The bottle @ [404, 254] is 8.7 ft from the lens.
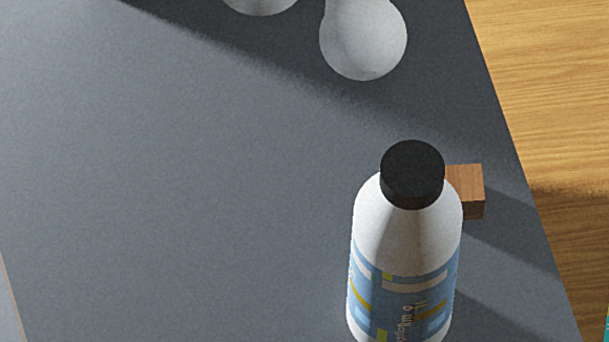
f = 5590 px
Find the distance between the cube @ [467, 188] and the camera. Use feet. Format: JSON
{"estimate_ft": 9.1}
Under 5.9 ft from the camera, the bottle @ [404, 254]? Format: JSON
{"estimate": false}
